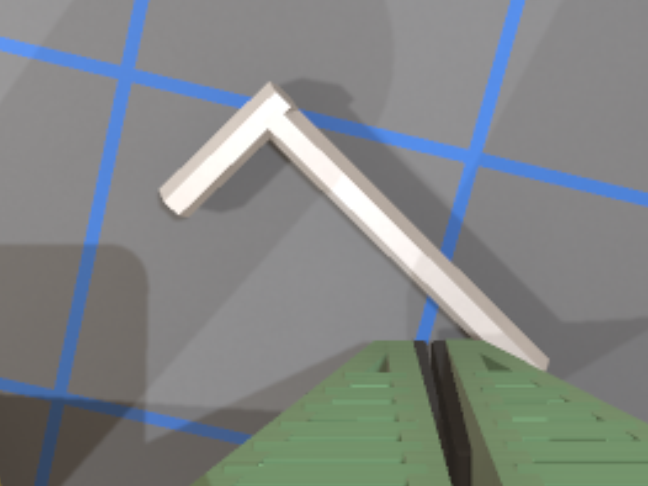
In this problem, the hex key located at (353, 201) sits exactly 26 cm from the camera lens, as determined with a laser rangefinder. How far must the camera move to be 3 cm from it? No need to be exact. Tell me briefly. That would be 23 cm.
